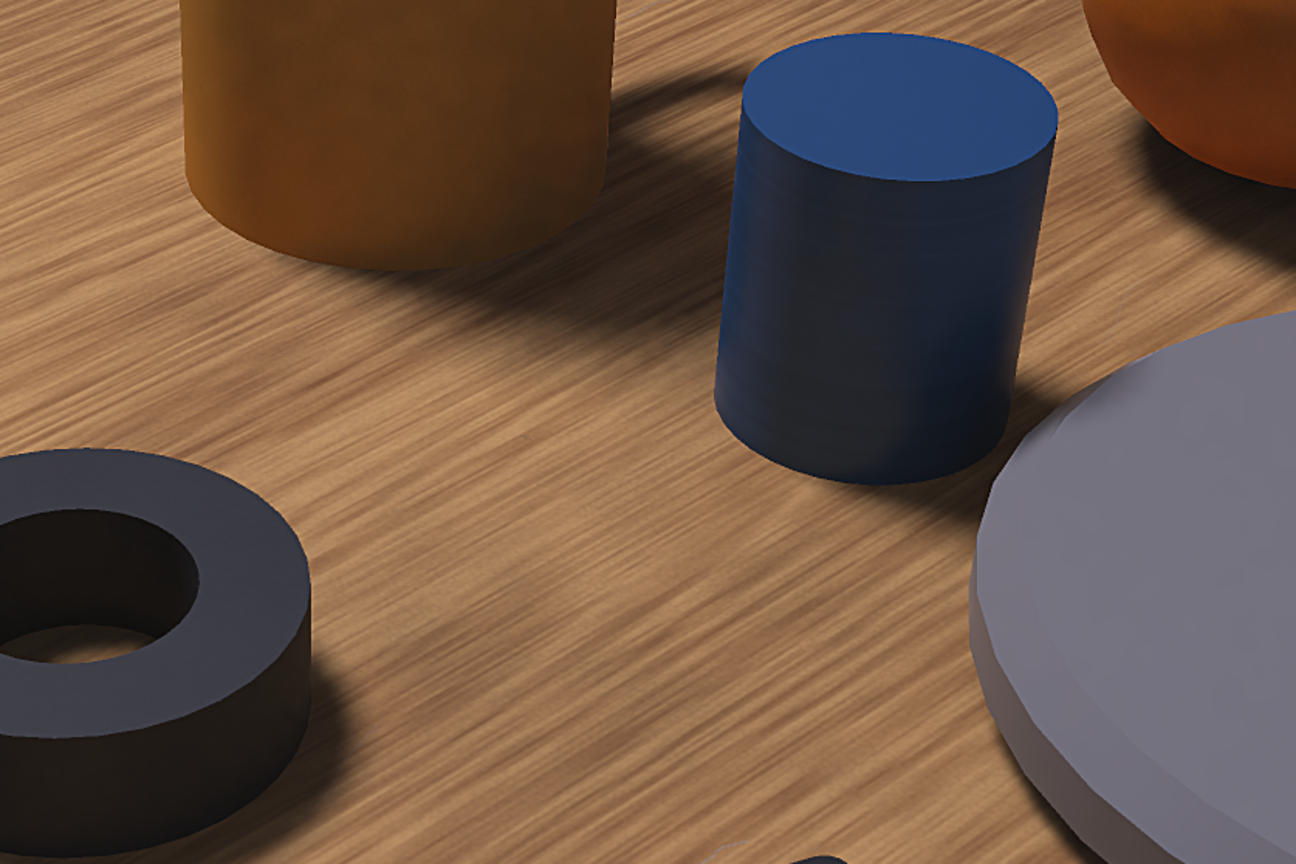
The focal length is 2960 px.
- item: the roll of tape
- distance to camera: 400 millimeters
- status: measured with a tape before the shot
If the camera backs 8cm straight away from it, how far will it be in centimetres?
It works out to 48cm.
